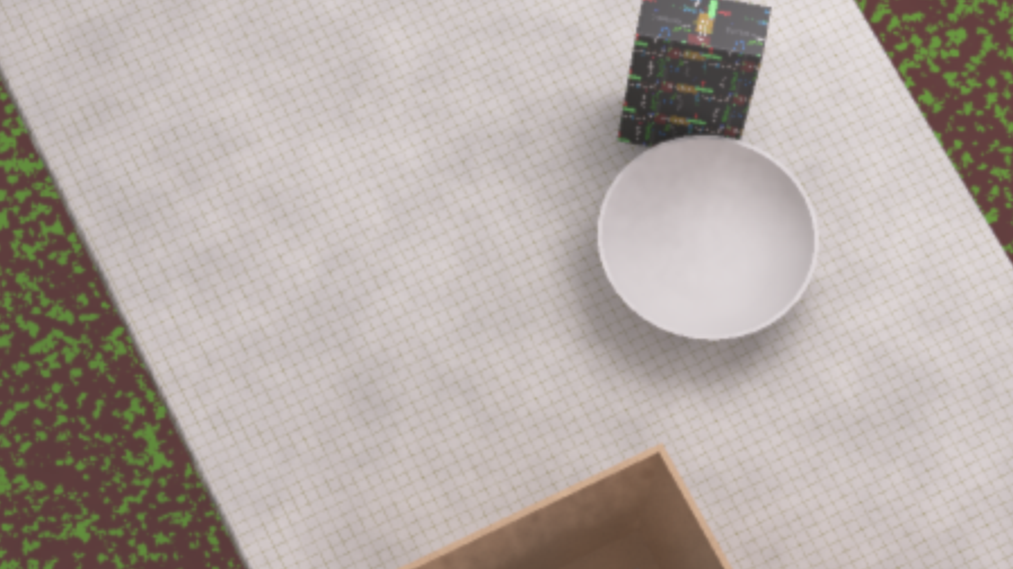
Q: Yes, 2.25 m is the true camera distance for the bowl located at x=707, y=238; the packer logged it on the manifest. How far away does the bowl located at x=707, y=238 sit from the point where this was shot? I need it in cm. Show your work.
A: Depth = 225.0 cm (as stated)
So the depth is 225.0 cm.
